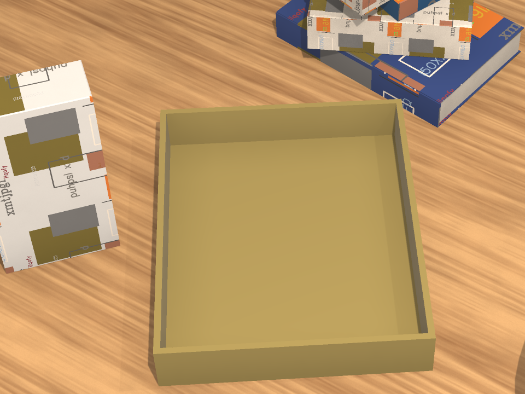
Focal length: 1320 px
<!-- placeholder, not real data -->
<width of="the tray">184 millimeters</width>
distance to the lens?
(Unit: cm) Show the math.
Actual size: about 20.3 cm
Endpoints: (156, 248), (420, 233)
Size in pixels = sqrt((420 - 156)^2 + (248 - 233)^2) = 264 px
Distance from the camera = focal length * actual size / size in pixels = 1320 * 20.3 / 264 = 101.5 cm
